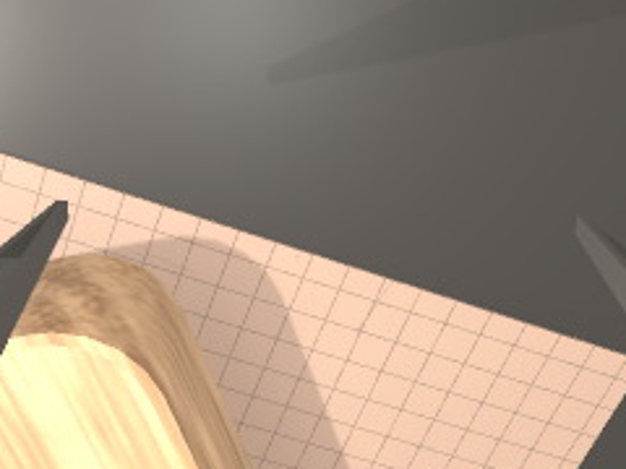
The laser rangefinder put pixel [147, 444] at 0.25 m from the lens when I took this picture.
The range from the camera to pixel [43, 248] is 0.14 m.
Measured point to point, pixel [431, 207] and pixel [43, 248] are 0.113 m apart.
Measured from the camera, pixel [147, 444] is 0.25 m away.
